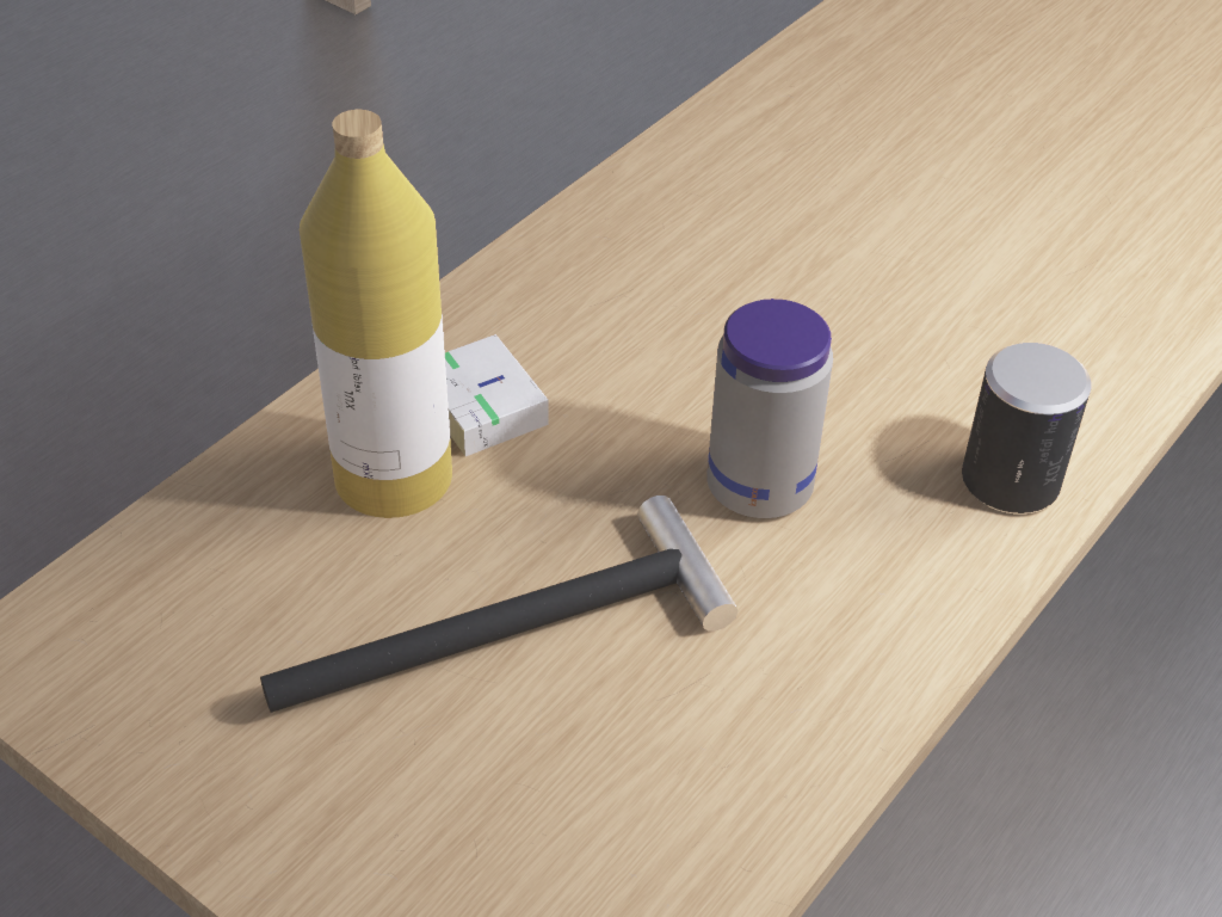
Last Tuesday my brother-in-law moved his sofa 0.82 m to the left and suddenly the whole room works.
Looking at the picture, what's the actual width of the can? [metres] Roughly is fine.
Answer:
around 0.07 m
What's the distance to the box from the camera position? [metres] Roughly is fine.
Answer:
around 1.28 m
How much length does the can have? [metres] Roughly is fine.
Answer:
around 0.12 m
